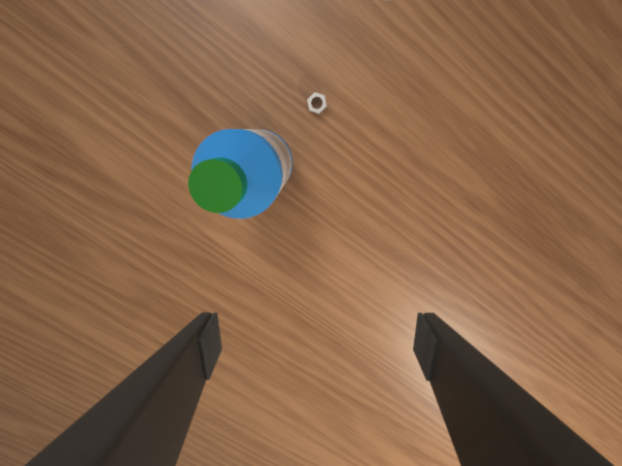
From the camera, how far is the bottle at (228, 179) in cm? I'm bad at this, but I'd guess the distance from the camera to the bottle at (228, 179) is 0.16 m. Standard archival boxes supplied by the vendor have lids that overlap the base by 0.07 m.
16.5 centimetres
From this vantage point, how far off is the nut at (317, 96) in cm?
27.3 centimetres
